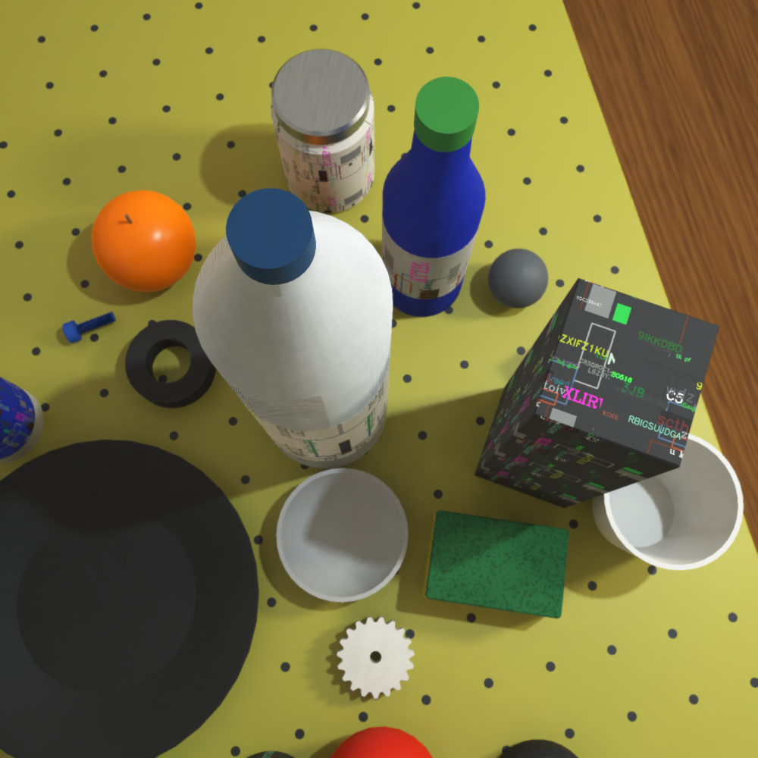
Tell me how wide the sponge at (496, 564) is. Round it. 6 cm
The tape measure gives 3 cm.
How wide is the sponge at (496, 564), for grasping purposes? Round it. 3 cm
